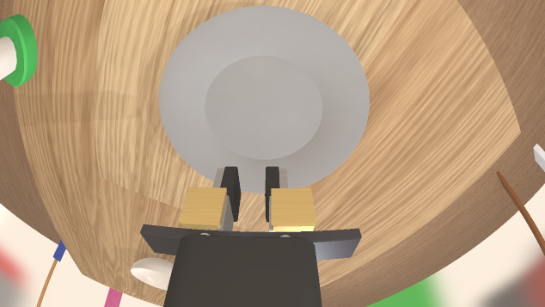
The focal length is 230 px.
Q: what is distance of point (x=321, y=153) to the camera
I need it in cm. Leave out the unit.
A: 22.2
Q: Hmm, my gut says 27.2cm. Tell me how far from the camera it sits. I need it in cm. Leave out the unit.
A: 22.2
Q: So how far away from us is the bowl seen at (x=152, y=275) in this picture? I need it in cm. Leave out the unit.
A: 43.7
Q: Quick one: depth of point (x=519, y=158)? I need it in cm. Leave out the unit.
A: 139.8
